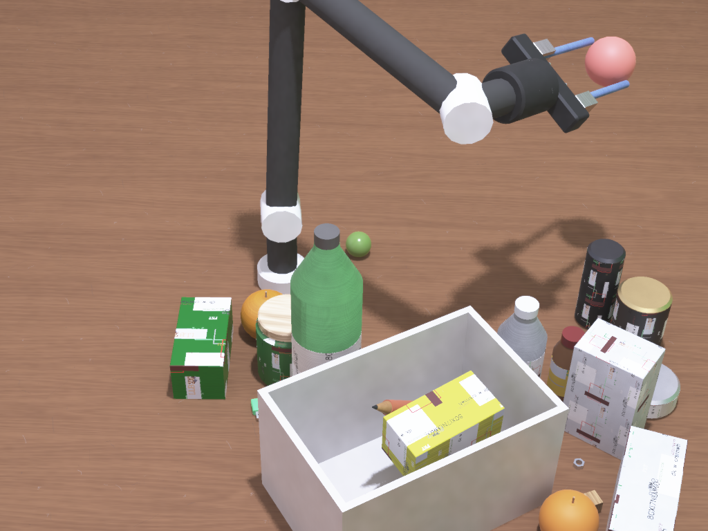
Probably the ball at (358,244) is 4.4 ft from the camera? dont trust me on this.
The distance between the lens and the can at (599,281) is 5.3 ft.
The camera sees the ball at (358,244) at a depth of 5.8 ft.
